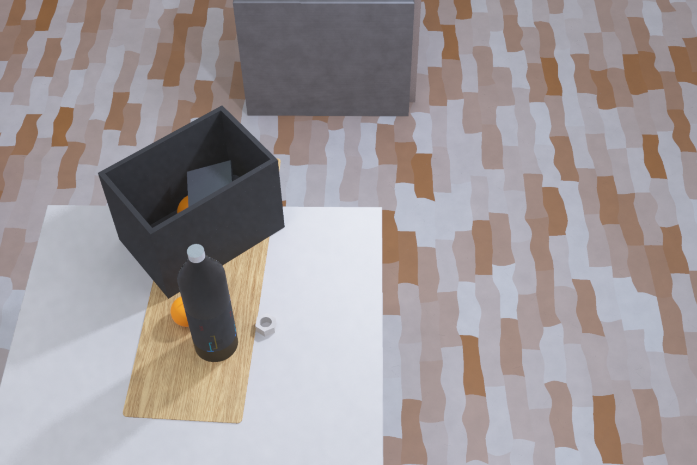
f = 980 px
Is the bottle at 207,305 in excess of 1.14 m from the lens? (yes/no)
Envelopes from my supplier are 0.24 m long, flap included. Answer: Yes
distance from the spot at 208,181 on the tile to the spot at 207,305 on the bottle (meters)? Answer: Estimated: 0.37 m.
